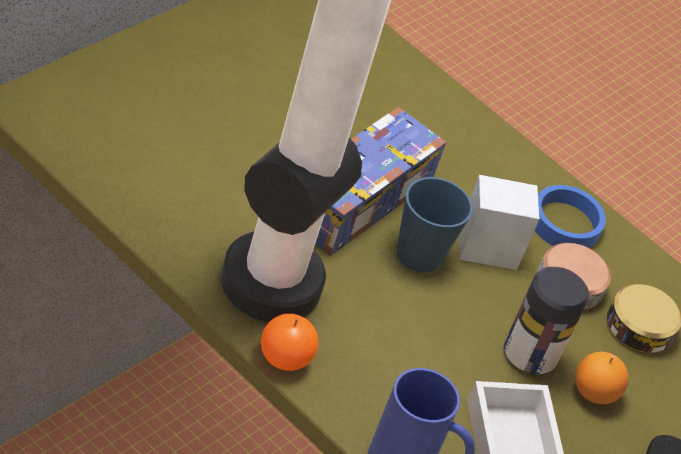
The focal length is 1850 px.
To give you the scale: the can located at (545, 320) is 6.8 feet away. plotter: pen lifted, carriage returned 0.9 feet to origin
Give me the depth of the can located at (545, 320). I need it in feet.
6.8
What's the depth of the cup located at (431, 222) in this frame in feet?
7
